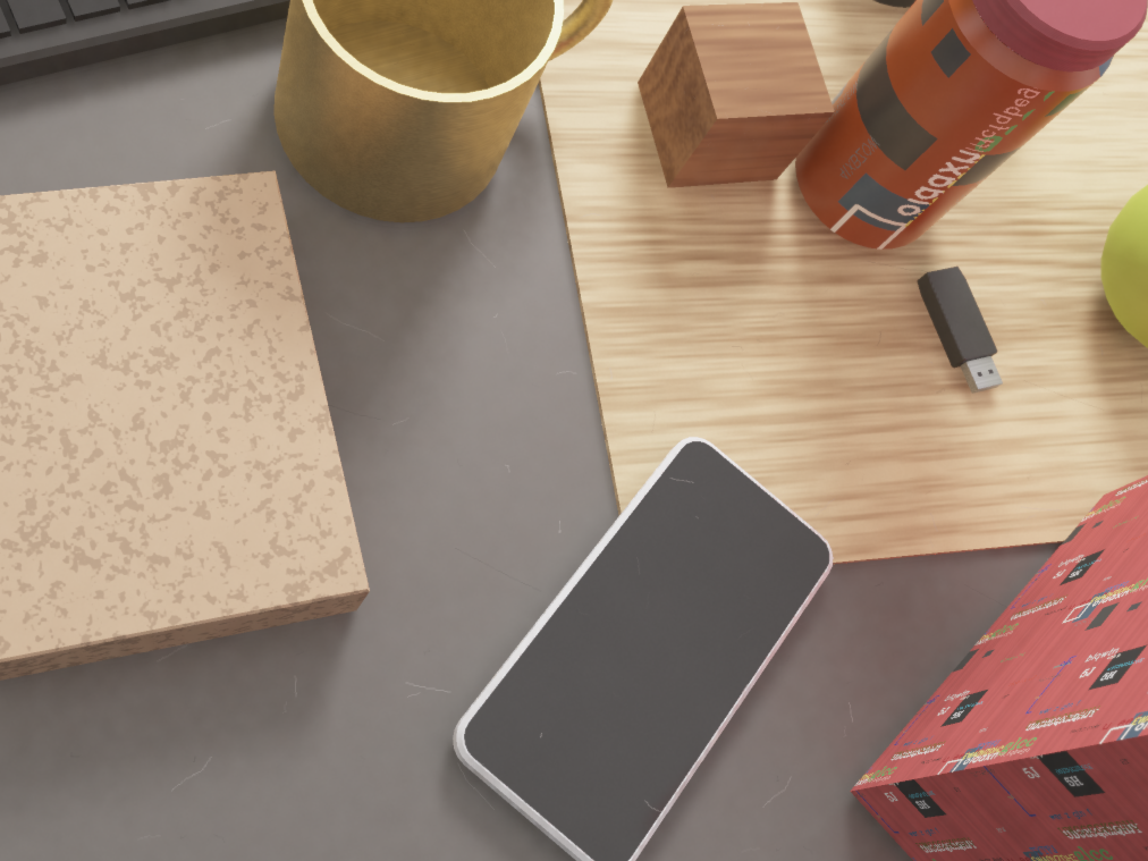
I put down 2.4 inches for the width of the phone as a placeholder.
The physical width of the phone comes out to 2.7 inches.
